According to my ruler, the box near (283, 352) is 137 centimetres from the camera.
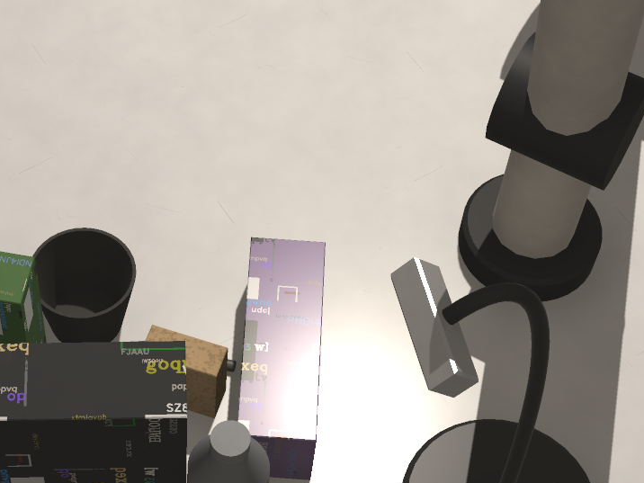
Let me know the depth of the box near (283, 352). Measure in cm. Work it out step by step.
Depth = 137.0 cm (your figure)
So the depth is 137.0 cm.
